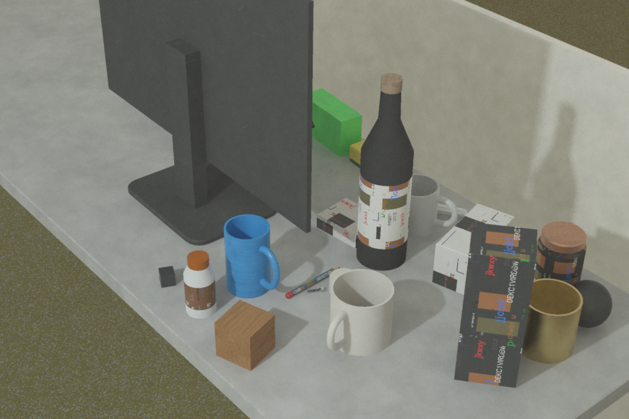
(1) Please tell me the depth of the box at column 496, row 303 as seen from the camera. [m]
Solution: 1.26 metres.
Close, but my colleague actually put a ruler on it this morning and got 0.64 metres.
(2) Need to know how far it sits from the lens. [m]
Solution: 0.64 metres.
